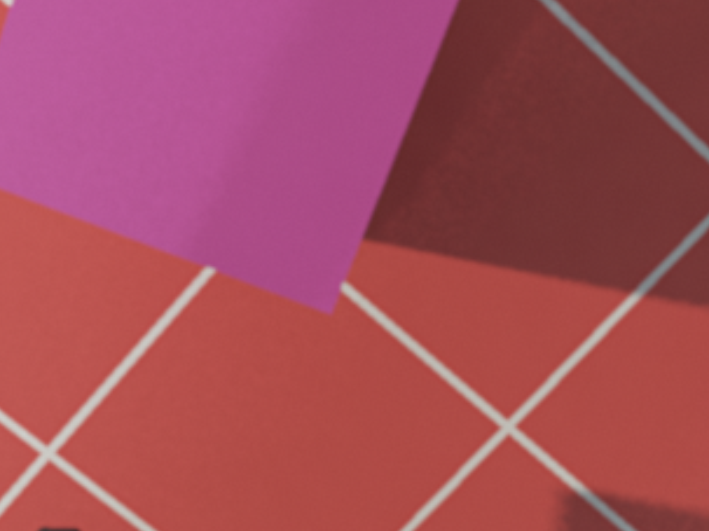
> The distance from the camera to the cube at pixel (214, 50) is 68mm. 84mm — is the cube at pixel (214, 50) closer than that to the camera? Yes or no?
Yes.
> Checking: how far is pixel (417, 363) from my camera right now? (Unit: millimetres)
The depth is 106mm.
